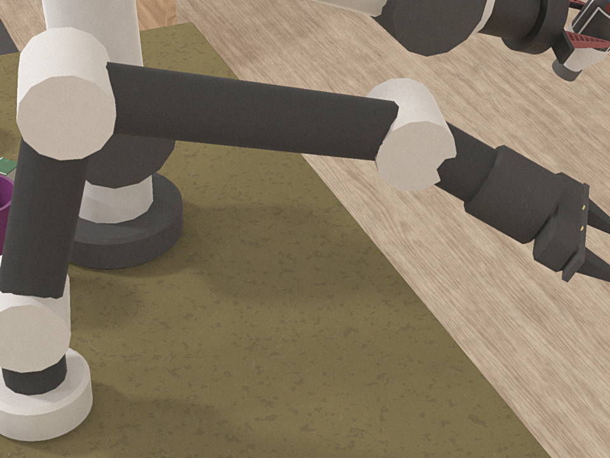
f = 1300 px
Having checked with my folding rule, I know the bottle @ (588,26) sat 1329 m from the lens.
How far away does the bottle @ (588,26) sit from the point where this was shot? That 1329 m doesn't fit this picture. I'd estimate 1329 millimetres.
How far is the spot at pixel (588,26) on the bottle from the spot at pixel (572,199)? 341 millimetres
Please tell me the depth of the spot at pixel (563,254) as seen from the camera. 1000 millimetres
